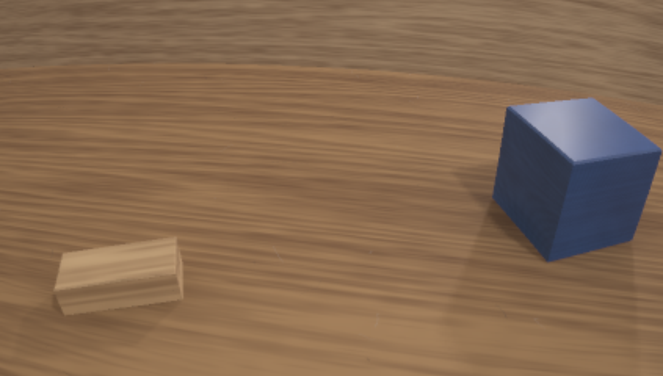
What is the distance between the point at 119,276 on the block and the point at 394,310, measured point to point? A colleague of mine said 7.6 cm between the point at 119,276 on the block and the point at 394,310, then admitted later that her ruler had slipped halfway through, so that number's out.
9.5 cm.
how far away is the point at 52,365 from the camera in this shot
17 cm.
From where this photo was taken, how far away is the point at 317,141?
28.8 cm.
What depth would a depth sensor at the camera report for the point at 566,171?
18.8 cm.
